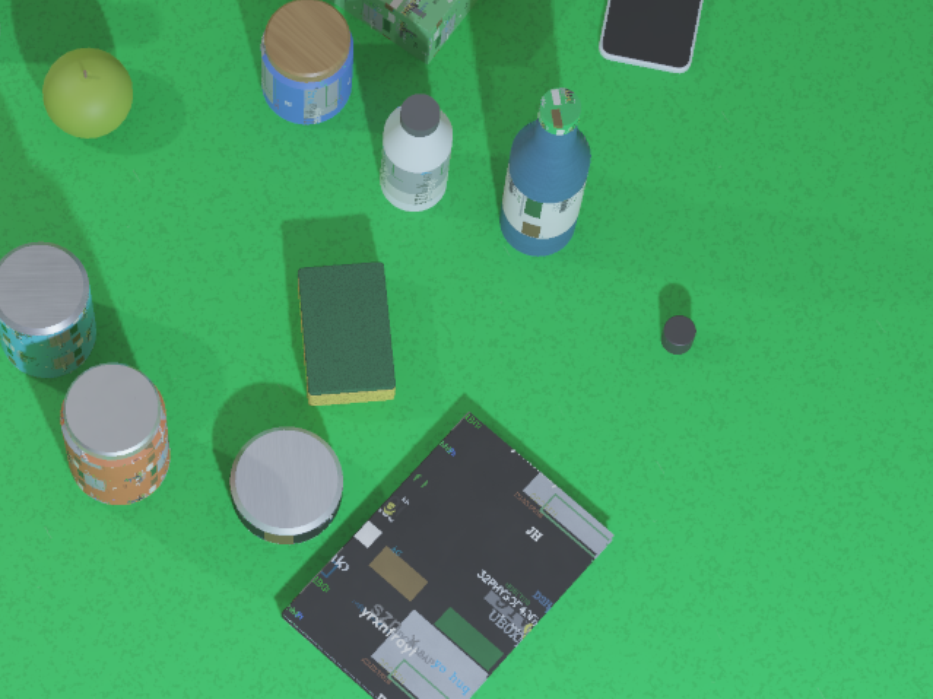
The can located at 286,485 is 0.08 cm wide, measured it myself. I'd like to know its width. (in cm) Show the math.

0.08 cm can't be right, so I'll go by the picture.
Distance: about 252.3 cm
Endpoints: (231, 485), (342, 485)
Size in pixels = 342 - 231 = 111 px
Focal length: about 3370 px
True size = distance * size in pixels / focal length = 252.3 * 111 / 3370 = 8.3 cm
